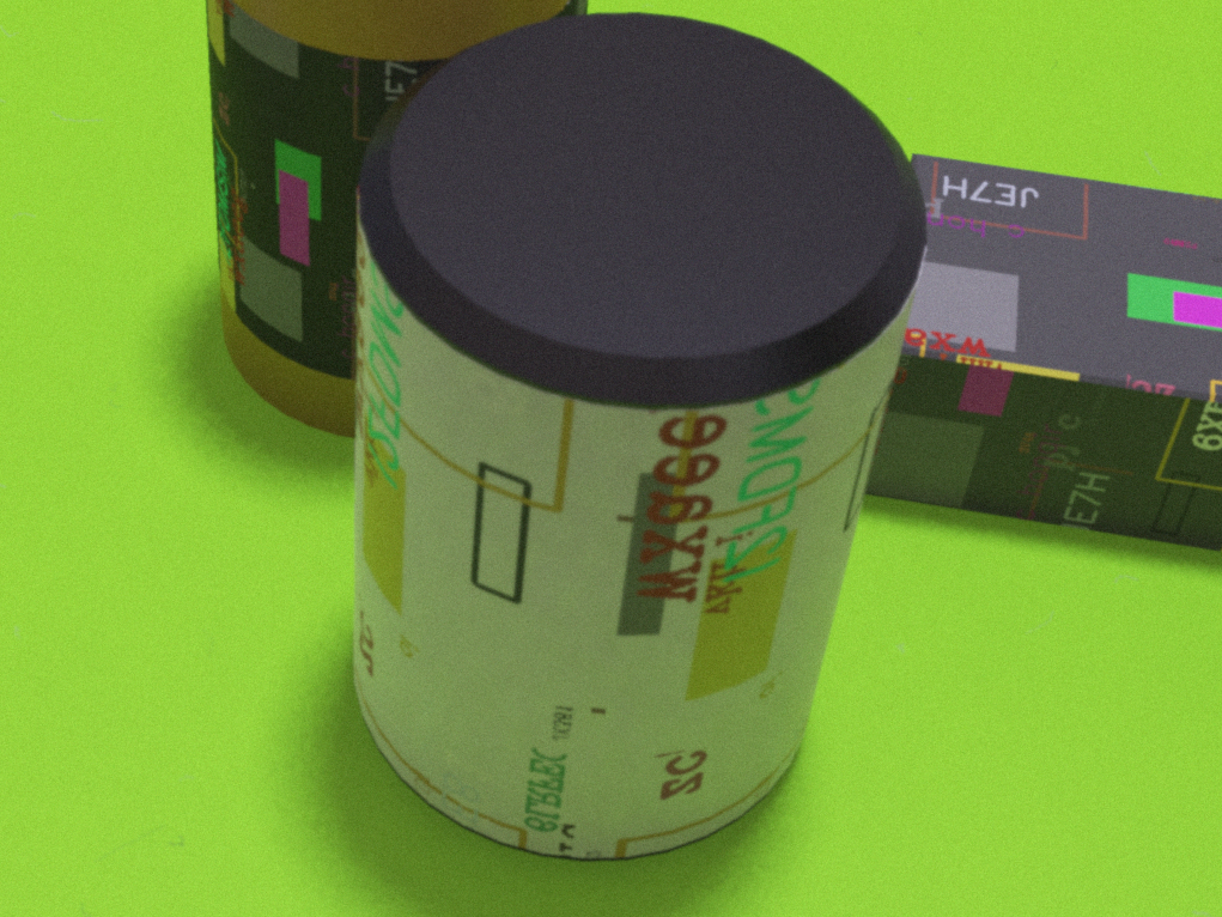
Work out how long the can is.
I'd say 12.6 cm.

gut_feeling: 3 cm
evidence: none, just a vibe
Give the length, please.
close to 12.6 cm

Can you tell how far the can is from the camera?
29.7 cm.

